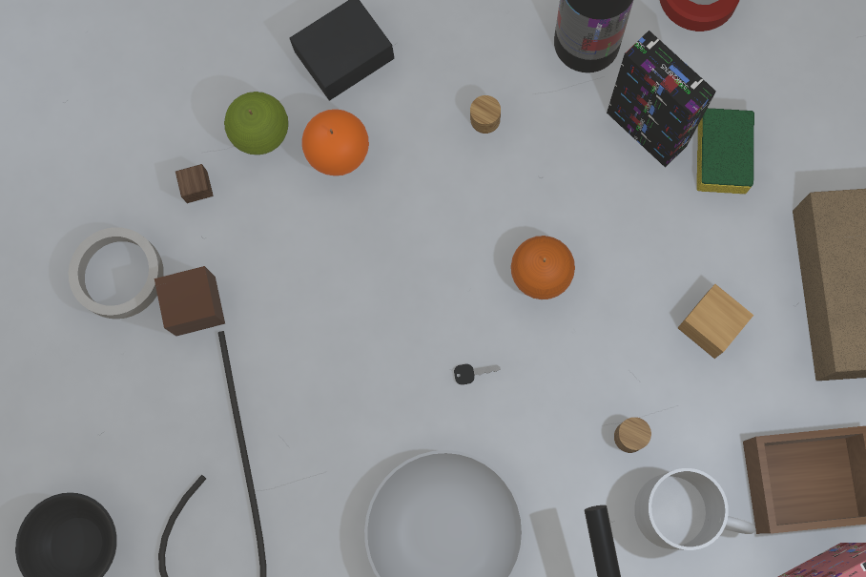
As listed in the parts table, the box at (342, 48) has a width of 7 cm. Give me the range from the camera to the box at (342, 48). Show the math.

Physical span = 7.0 cm (as stated)
Edges: (307, 70), (377, 25)
Apparent span = √((377 - 307)² + (70 - 25)²) = 83 px
Focal length ≈ 1240 px
Depth = focal length × physical span / apparent span = 1240 × 7.0 / 83 = 104.6 cm
